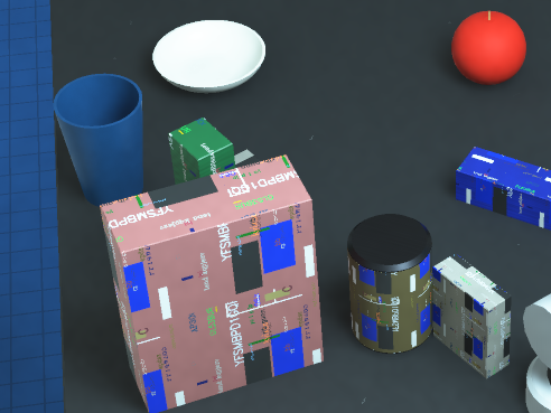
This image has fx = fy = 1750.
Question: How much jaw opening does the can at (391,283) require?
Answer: 0.07 m

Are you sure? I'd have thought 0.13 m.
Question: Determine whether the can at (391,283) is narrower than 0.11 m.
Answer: yes

